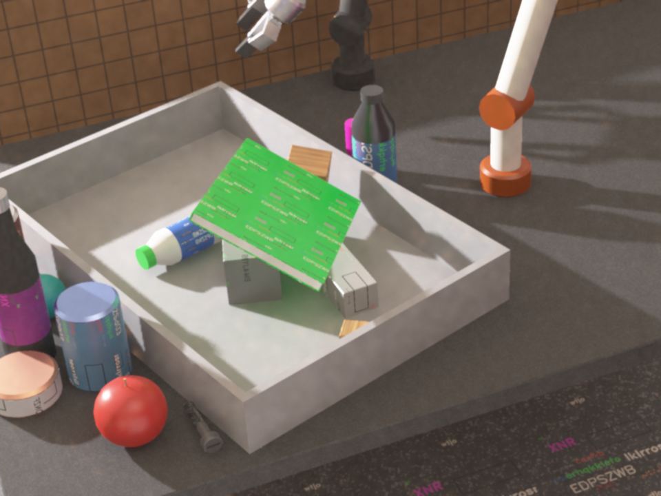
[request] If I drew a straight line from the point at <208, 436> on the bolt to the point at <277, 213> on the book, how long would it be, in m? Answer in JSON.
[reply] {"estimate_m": 0.3}
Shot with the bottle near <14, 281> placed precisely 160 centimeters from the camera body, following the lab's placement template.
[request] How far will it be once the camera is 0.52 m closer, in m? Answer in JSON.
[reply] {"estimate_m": 1.08}
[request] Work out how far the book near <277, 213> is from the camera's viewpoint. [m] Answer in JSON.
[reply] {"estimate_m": 1.69}
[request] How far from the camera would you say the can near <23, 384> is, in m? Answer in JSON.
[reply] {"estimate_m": 1.6}
